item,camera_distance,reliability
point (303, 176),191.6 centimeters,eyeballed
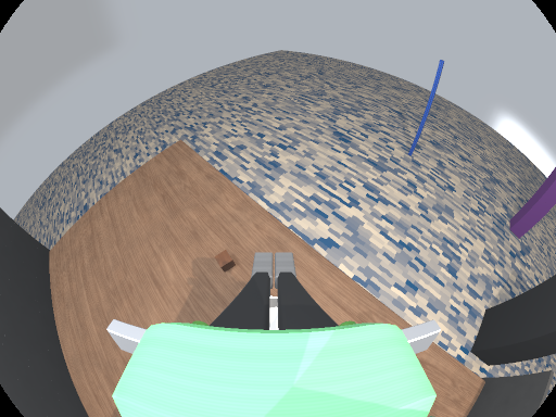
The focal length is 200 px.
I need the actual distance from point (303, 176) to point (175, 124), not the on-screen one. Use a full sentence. From point (303, 176) to point (175, 124) it is 182.9 centimeters.
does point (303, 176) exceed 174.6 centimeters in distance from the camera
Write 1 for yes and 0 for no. 0
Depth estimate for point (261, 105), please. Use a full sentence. In camera coordinates, point (261, 105) has a depth of 222.3 centimeters.
